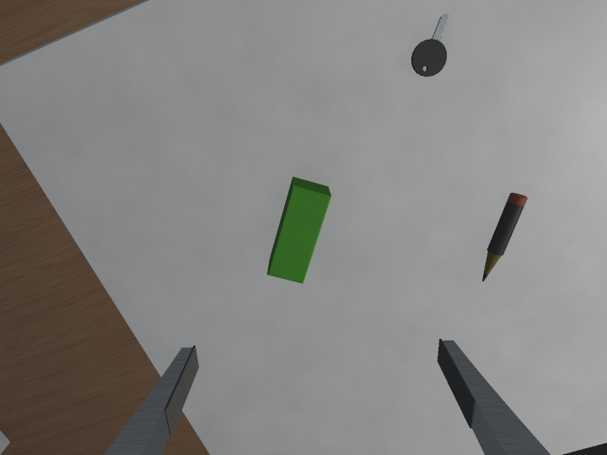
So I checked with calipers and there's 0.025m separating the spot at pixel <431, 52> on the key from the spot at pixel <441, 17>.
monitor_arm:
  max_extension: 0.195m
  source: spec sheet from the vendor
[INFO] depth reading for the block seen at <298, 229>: 0.309m.
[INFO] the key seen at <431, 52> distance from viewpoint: 0.293m.
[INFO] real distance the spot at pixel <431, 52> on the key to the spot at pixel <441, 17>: 0.025m.
